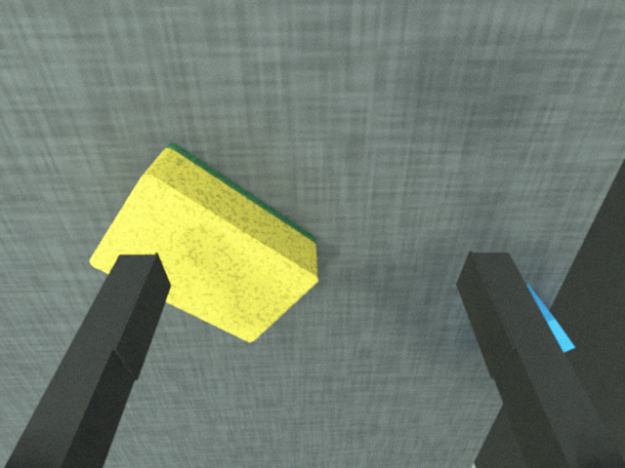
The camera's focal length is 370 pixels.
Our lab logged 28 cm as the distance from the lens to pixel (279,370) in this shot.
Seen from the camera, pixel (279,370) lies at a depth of 28 cm.
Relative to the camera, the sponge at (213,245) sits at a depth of 16.6 cm.
